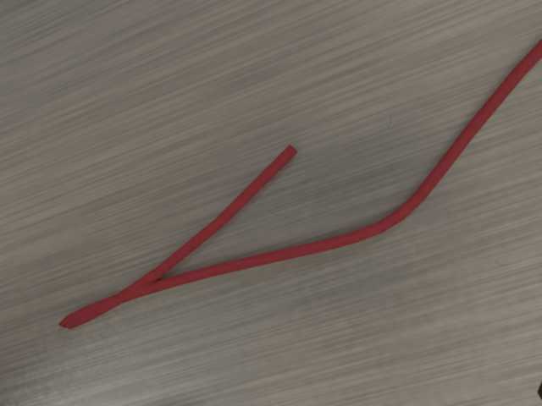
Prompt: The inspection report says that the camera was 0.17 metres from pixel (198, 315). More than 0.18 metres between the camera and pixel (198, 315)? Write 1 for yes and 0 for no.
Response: 0

